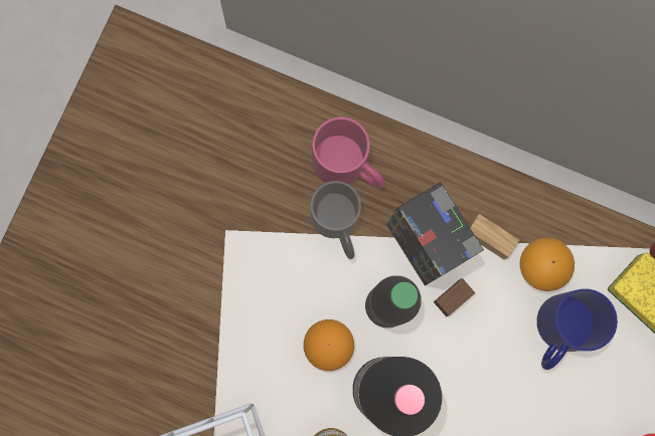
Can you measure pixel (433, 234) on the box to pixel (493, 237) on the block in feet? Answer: Around 0.5 feet, point to point.
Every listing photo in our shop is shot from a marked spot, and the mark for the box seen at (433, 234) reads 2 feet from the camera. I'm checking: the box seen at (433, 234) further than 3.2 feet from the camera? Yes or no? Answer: No
